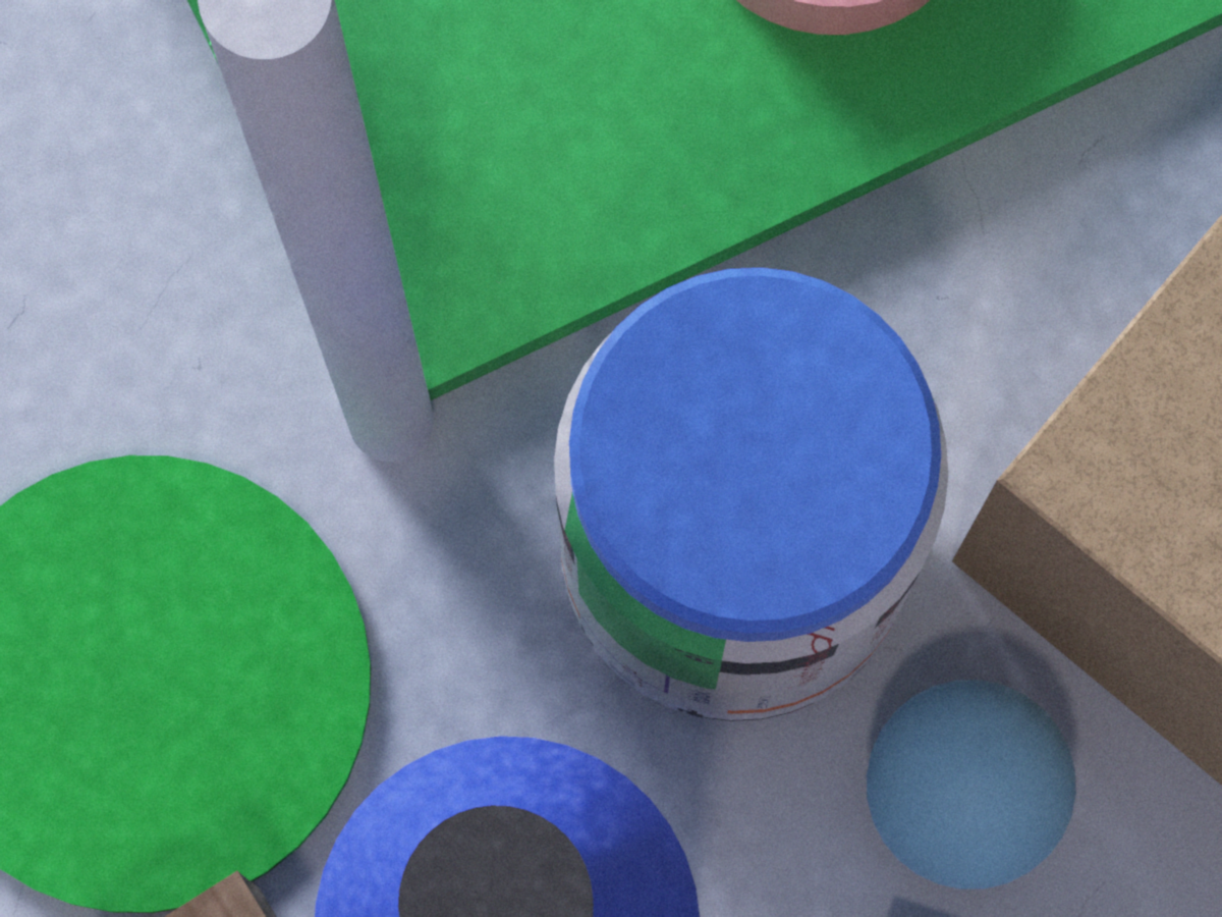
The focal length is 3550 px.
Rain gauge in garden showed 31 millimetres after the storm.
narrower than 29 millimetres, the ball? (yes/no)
no

